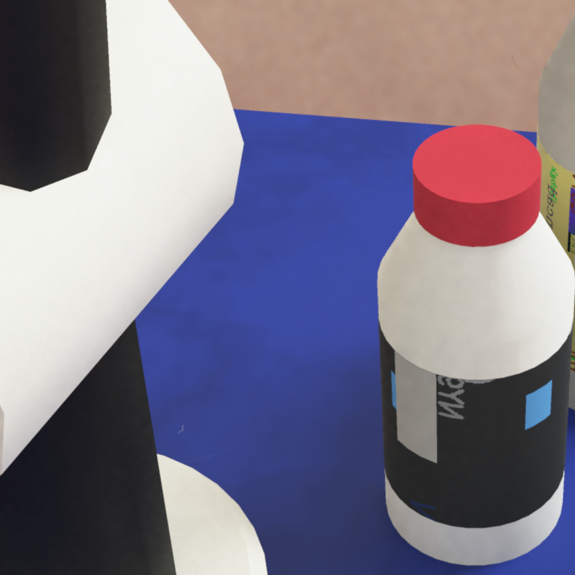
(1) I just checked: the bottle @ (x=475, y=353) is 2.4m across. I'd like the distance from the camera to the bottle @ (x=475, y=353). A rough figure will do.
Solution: It's about 0.42m away.
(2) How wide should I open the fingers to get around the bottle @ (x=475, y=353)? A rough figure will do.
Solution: Roughly 0.05m. The 2.4m figure must have the wrong number or unit.
